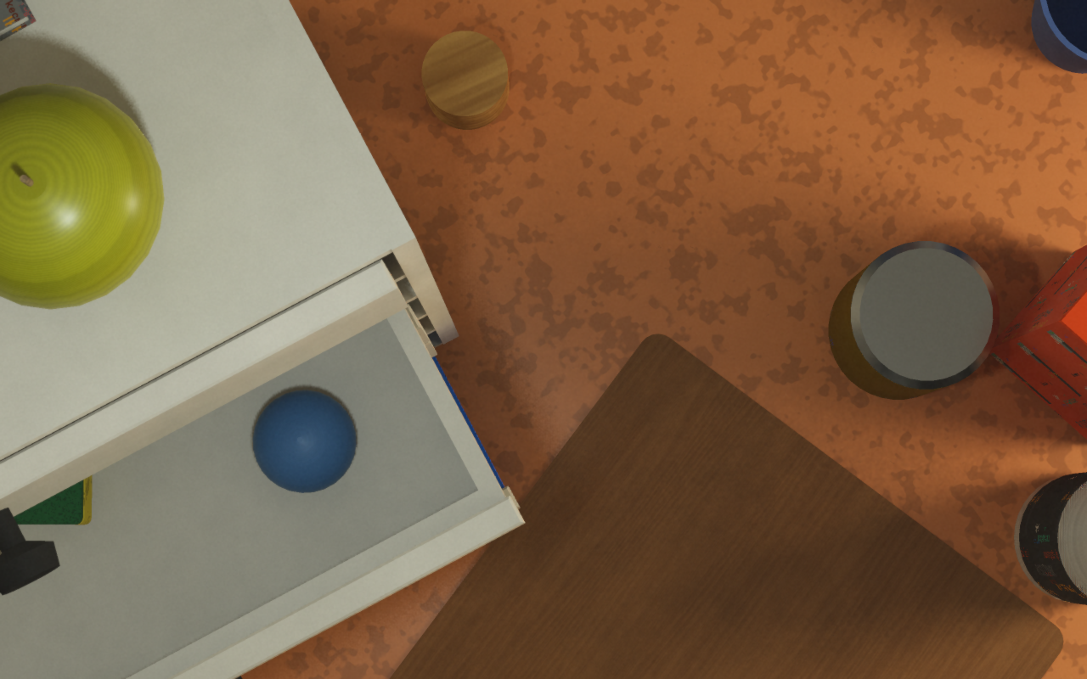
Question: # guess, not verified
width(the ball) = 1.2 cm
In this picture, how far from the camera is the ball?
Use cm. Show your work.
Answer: Actual span ≈ 4.2 cm
Endpoints: (268, 405), (340, 477)
Span in pixels = sqrt((340 - 268)^2 + (477 - 405)^2) = 102 px
Focal length ≈ 2600 px
Depth = focal length * actual span / span in pixels = 2600 * 4.2 / 102 = 107.1 cm
